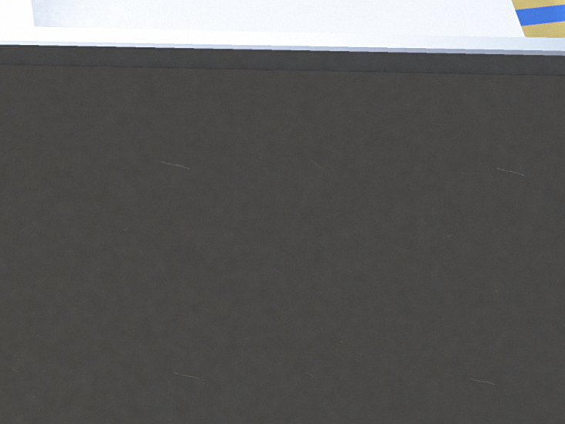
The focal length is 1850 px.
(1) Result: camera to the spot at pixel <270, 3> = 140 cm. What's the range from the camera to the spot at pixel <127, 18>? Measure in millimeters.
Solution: approximately 1387mm
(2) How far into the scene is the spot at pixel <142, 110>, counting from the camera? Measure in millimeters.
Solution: approximately 804mm
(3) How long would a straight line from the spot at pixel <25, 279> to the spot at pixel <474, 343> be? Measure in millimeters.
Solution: approximately 222mm
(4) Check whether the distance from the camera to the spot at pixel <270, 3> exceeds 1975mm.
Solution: no
